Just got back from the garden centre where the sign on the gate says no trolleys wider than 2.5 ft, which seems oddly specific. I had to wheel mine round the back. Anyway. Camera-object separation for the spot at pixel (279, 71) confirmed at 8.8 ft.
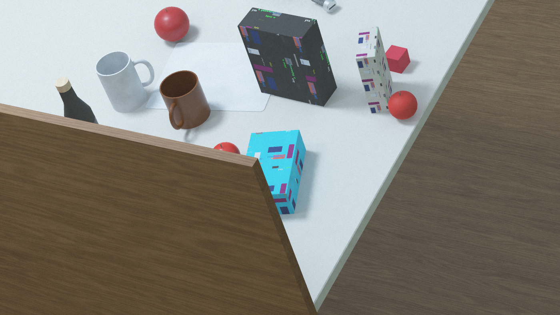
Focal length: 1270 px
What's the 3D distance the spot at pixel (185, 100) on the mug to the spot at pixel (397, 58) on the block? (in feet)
1.5 ft.

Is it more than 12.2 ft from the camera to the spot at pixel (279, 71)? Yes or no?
No.

